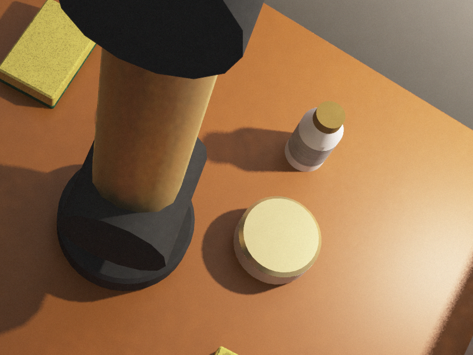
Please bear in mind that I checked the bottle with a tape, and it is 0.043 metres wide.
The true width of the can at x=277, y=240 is 0.088 metres.
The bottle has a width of 0.043 metres.
